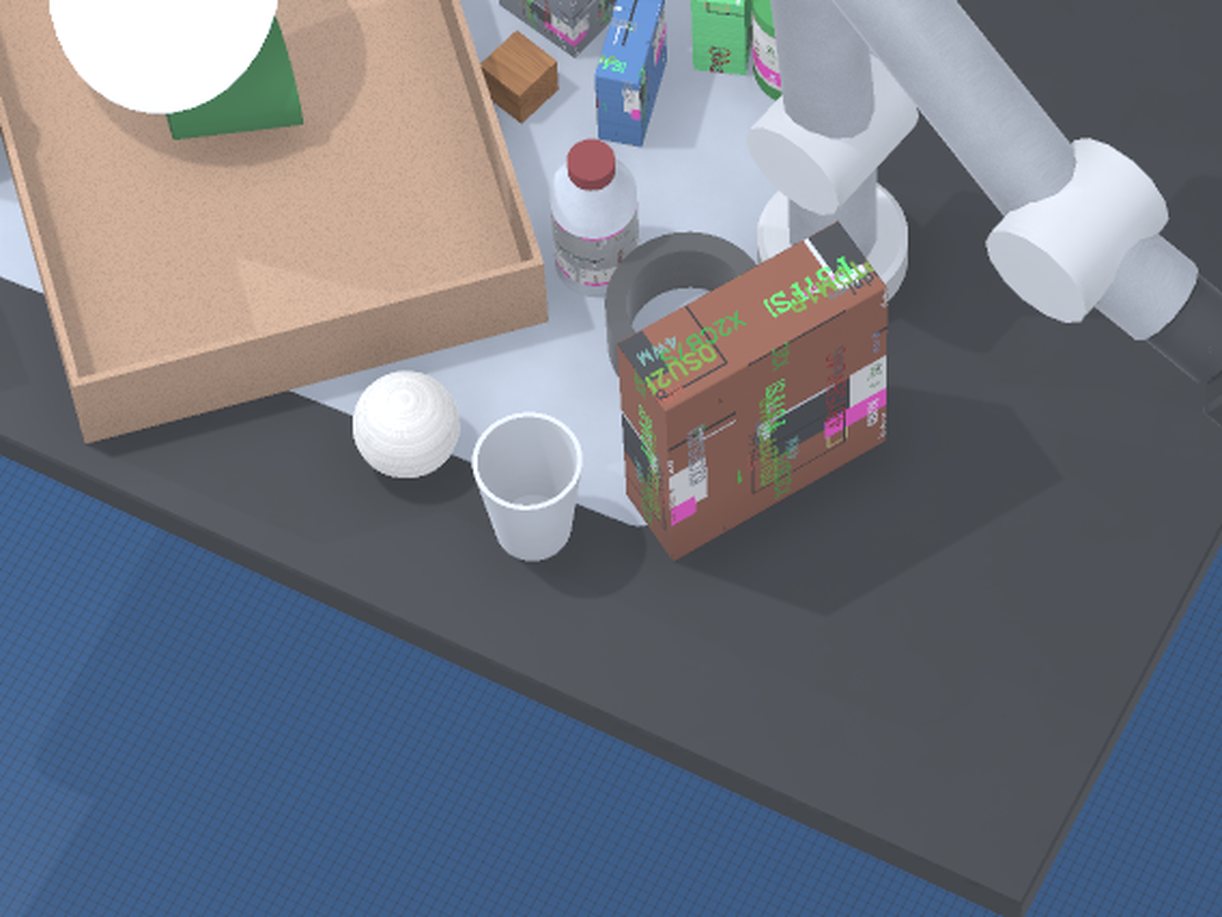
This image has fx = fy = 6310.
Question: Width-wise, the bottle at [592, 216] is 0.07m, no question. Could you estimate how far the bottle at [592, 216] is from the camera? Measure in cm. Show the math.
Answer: Physical size = 7.0 cm (given)
Edge pixels: (551, 221), (637, 215)
Apparent size = √((637 - 551)² + (221 - 215)²) = 86 px
Distance from the camera = focal length × physical size / apparent size = 6310 × 7.0 / 86 = 513.6 cm
